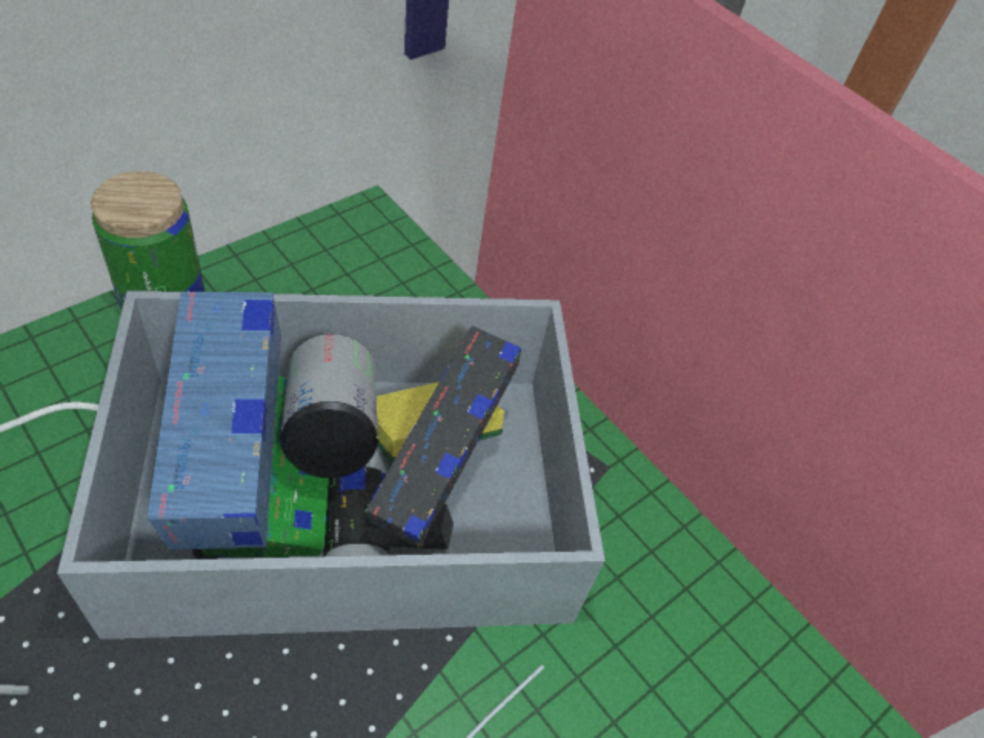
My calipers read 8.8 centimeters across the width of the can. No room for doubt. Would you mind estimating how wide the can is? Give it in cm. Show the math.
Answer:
Actual size ≈ 8.8 cm (from the question)
Answer: 8.8 cm
